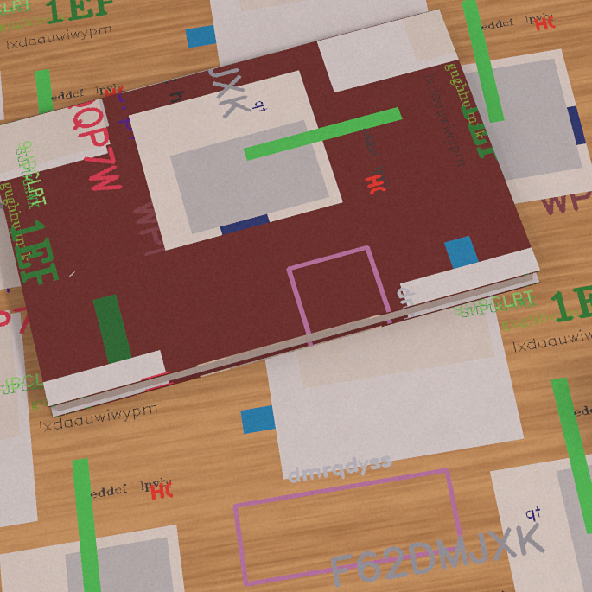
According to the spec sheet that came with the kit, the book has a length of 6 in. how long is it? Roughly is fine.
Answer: 6 in.
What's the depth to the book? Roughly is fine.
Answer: 24 in.
